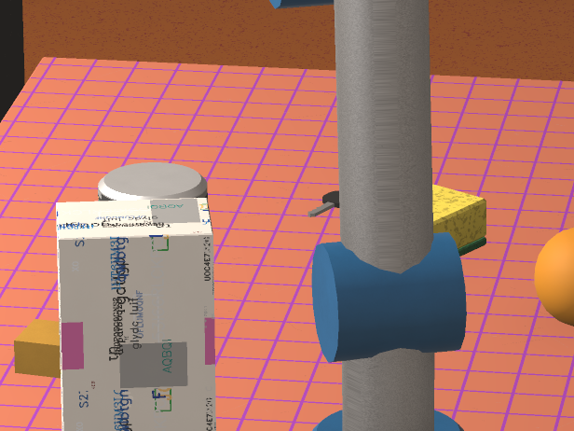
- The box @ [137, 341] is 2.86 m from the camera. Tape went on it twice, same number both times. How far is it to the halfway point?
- 1.43 m
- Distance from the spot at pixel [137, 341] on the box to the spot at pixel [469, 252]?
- 0.47 m
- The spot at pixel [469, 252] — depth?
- 3.27 m
